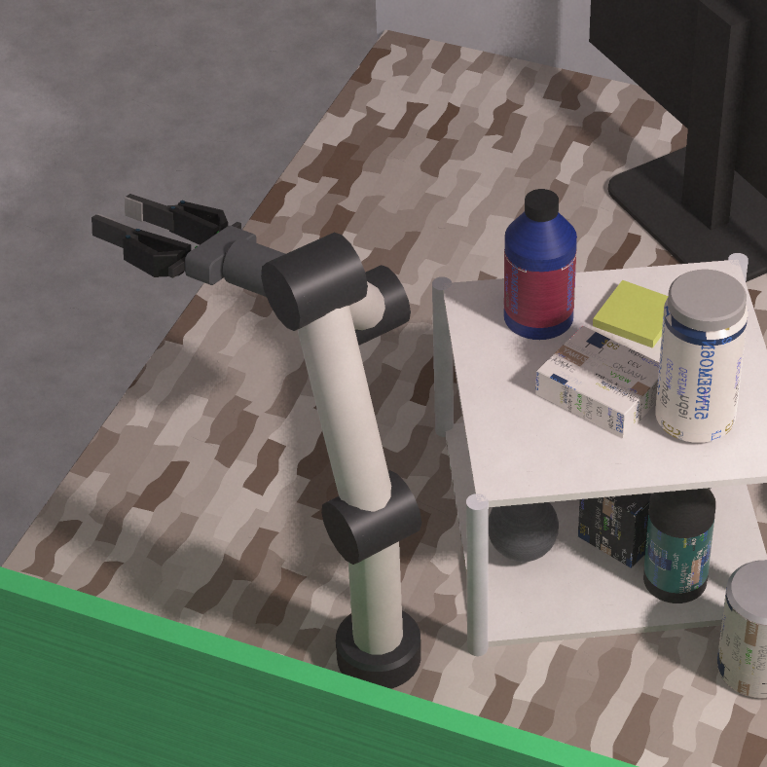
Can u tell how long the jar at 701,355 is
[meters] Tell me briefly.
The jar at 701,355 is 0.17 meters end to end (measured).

0.17 meters end to end.

